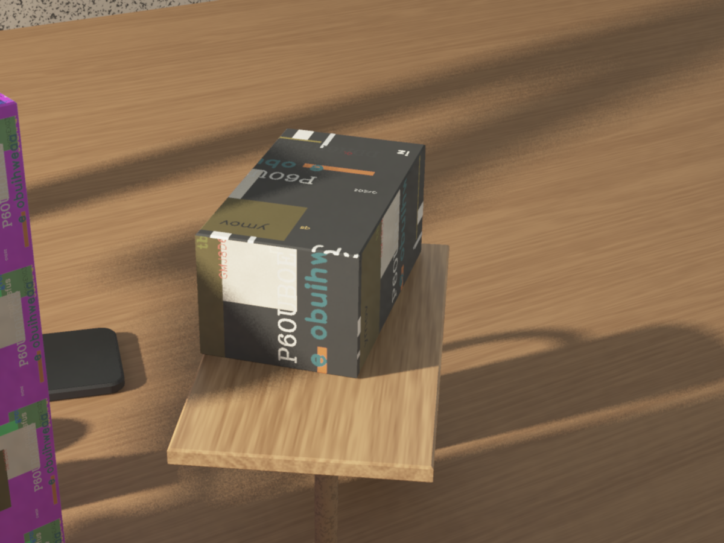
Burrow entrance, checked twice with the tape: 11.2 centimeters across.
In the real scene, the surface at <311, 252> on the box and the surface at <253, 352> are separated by 6 centimeters, point to point.
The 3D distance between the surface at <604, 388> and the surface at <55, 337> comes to 36.6 centimeters.
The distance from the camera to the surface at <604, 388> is 86.7 centimeters.
